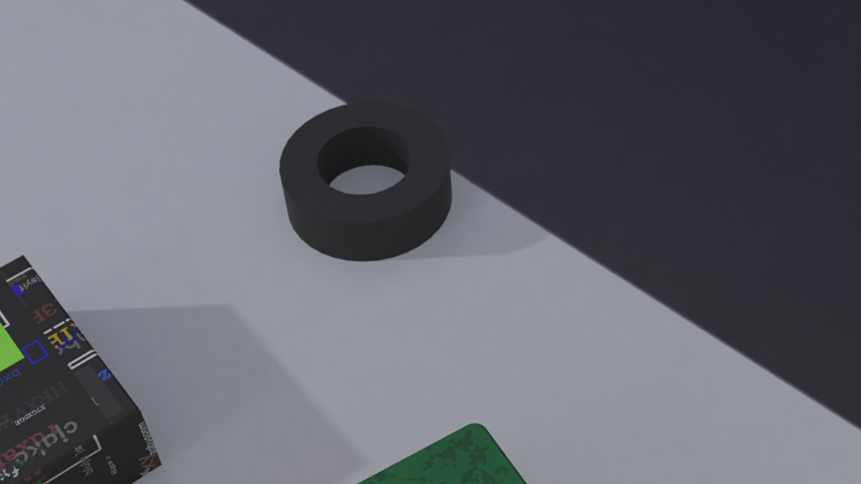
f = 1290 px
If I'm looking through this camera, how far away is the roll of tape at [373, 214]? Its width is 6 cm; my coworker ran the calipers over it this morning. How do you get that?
Physical span = 6.0 cm (as stated)
Opposite edges: (285, 197), (450, 164)
Span in the image = √((450 − 285)² + (197 − 164)²) = 168 px
Distance = focal length × physical span ÷ span in the image = 1290 × 6.0 ÷ 168 = 46.1 cm
